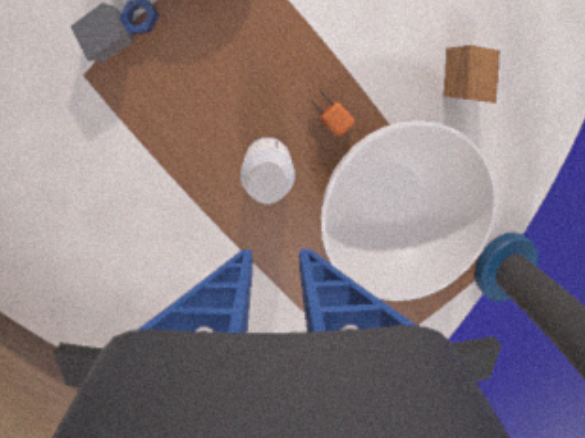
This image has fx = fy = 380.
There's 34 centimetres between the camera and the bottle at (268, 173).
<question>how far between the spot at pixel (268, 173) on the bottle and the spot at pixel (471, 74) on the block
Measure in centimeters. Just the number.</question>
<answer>24.8</answer>
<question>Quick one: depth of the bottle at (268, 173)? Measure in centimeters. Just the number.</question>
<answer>34</answer>
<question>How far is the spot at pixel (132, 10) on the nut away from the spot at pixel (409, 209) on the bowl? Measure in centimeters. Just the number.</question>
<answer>41.8</answer>
